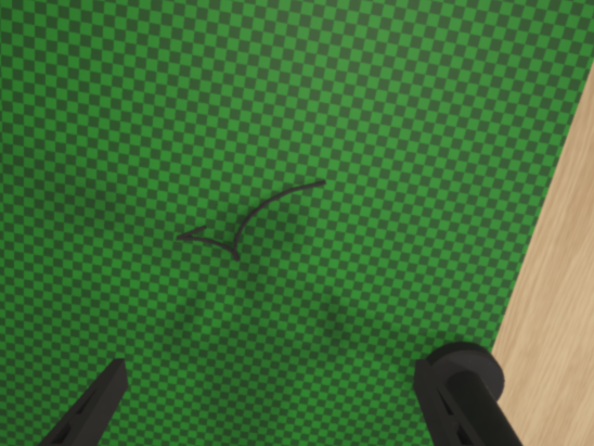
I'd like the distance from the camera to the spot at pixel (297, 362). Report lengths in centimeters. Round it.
49 cm.

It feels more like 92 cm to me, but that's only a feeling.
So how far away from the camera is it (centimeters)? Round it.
49 cm.

